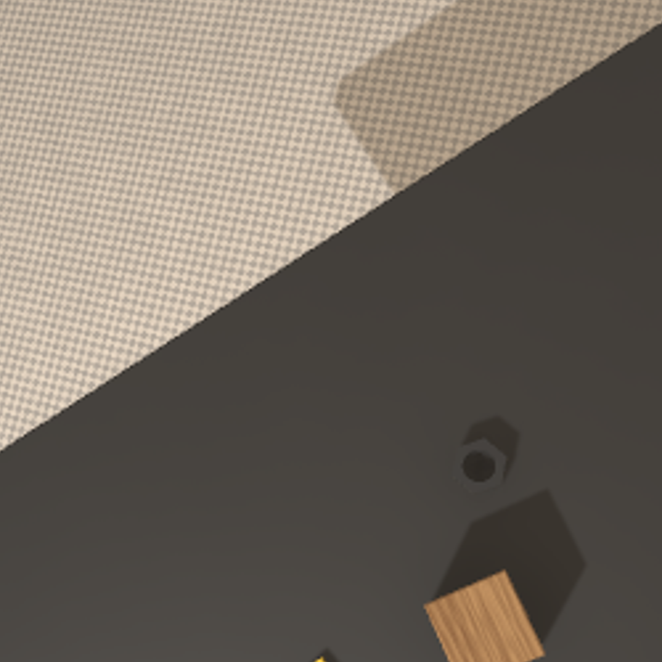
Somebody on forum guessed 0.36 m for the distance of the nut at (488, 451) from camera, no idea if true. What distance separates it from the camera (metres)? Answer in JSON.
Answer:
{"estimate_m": 0.432}
